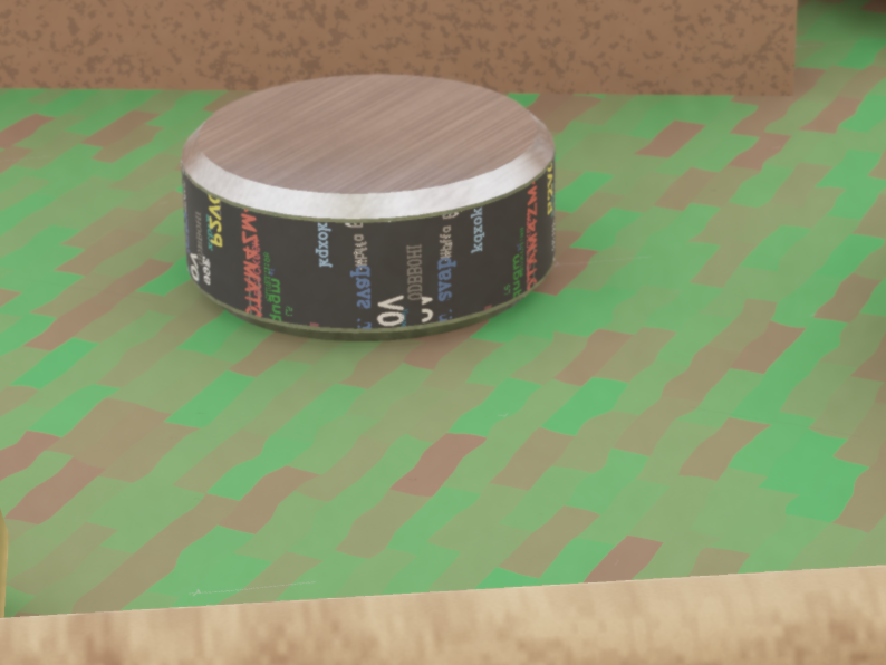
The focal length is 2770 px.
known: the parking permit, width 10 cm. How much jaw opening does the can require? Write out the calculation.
Depth ≈ 62.2 cm
Endpoints: (183, 207), (555, 207)
Size in pixels = 555 - 183 = 372 px
Physical size = depth × size in pixels / focal length = 62.2 × 372 / 2770 = 8.4 cm
